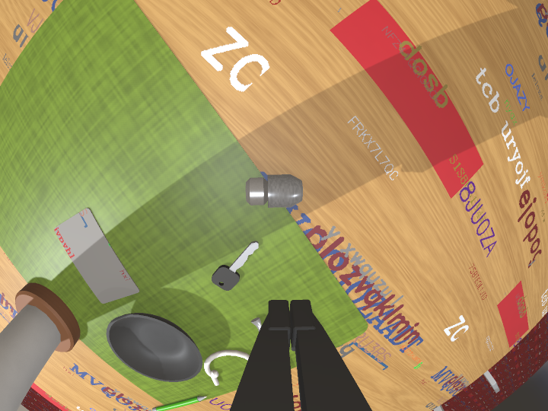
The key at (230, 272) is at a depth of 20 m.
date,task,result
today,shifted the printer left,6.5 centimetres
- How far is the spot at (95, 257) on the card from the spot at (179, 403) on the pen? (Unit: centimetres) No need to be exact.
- Approximately 22 centimetres.
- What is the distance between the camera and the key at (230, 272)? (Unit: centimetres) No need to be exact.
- I think there's been a mix-up: it looks like 20 centimetres, not 20 m.
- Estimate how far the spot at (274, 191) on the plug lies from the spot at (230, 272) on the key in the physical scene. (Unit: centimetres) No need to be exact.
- Approximately 8 centimetres.
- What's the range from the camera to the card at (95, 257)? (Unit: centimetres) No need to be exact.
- Approximately 20 centimetres.
